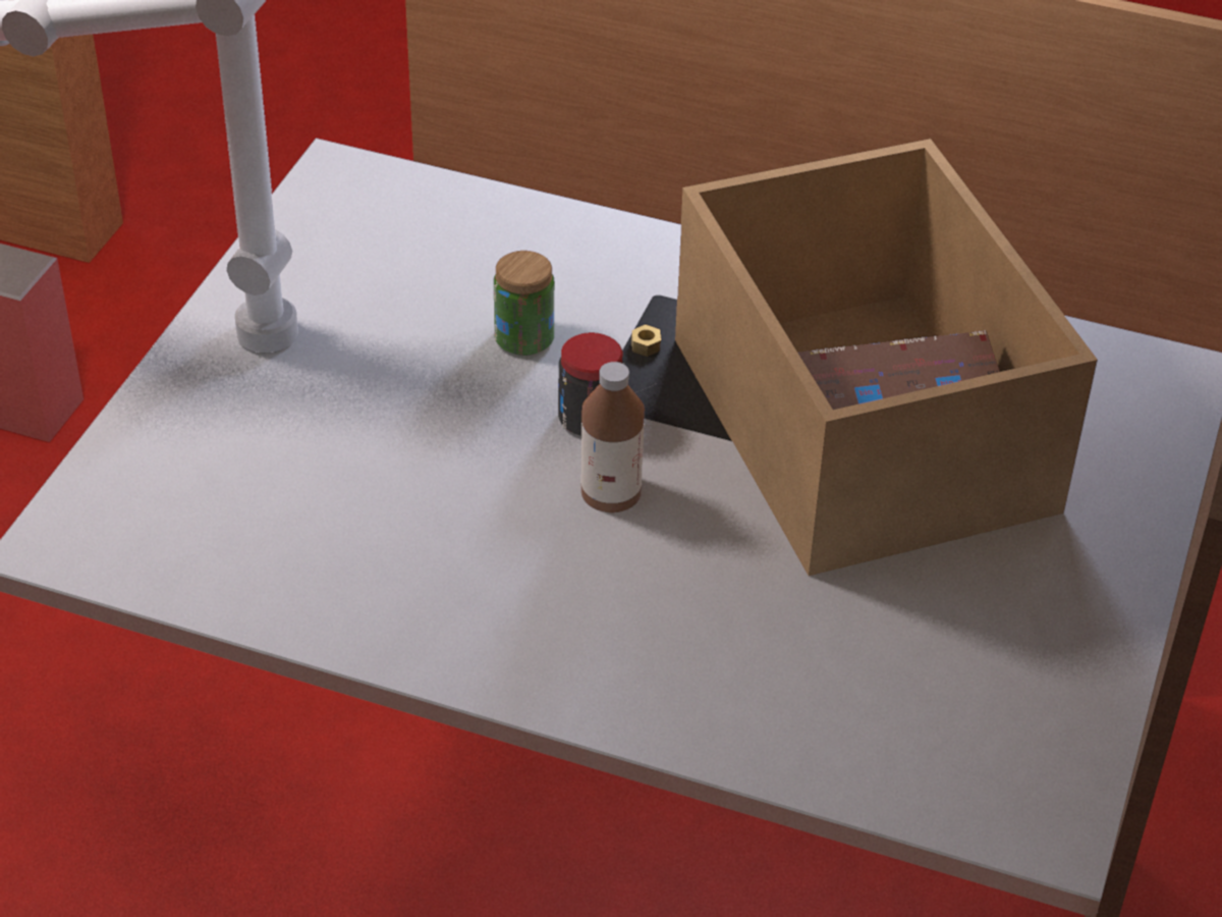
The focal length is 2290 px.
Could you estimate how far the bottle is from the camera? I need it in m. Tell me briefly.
The depth is 2.39m.
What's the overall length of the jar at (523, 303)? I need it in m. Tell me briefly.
I'd put the jar at (523, 303) at 0.12m.
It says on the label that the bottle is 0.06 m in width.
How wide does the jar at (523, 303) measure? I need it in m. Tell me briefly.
0.06m wide.
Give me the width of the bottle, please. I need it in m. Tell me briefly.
0.06m wide.
